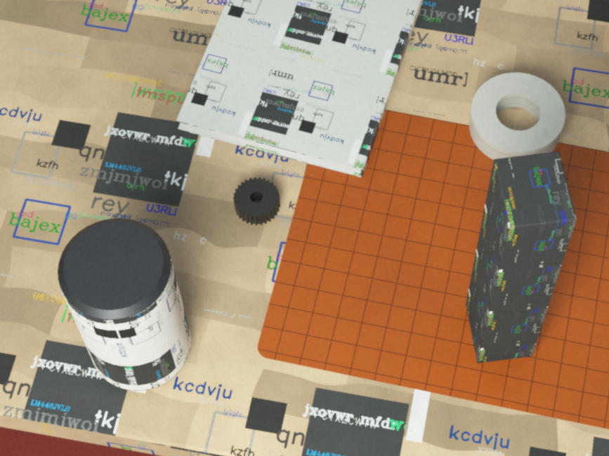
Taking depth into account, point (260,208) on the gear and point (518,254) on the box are 0.24 m apart.
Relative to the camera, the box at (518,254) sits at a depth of 0.75 m.
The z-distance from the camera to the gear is 0.92 m.
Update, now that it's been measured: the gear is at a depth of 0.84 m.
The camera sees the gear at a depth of 0.84 m.
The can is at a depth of 0.7 m.
